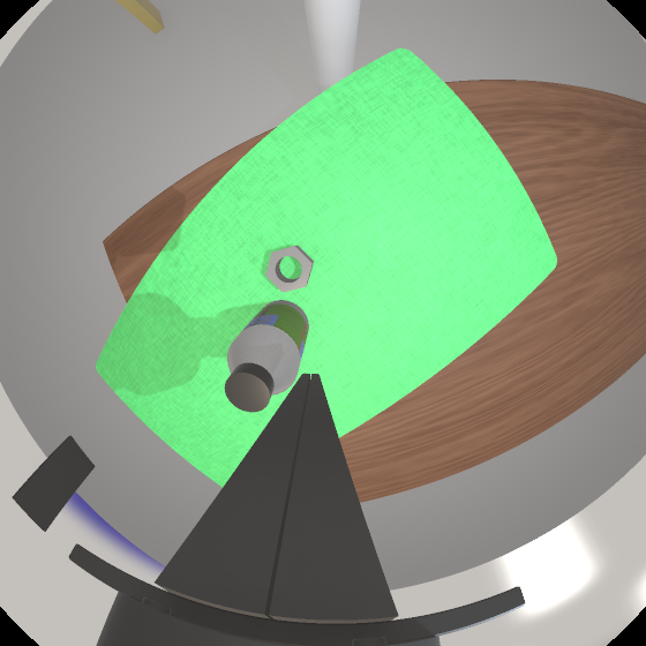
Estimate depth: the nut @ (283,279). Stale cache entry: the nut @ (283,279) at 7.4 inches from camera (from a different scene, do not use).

9.7 inches.

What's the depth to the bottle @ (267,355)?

6.8 inches.

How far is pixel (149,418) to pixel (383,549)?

103.2 inches.

